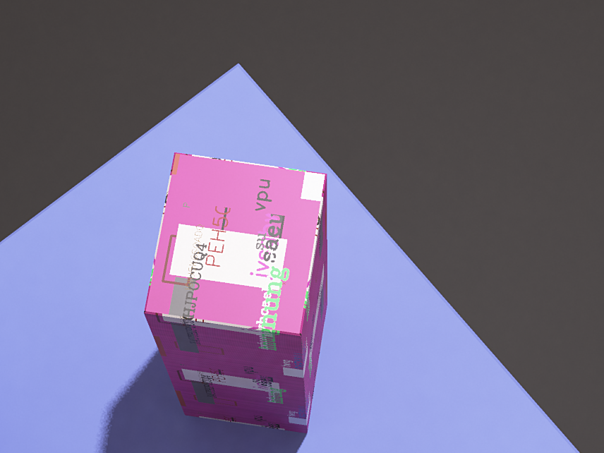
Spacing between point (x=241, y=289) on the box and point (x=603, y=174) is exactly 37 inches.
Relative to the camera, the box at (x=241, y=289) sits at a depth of 25.4 inches.
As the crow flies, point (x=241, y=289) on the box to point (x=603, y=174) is 37 inches.
